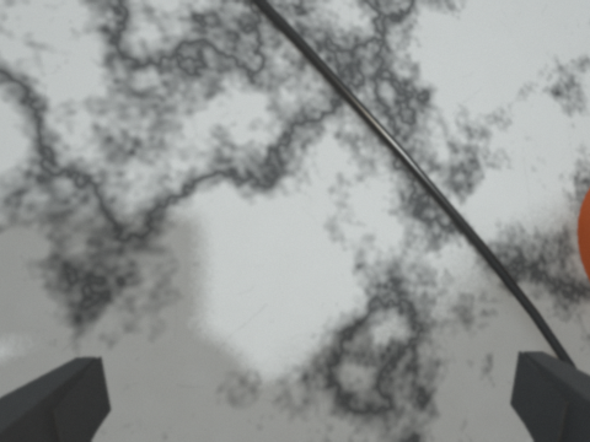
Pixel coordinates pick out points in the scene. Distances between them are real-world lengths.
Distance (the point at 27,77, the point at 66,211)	55 mm.
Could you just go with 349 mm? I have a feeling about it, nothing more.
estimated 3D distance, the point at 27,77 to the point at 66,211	55 mm.
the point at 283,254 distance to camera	164 mm.
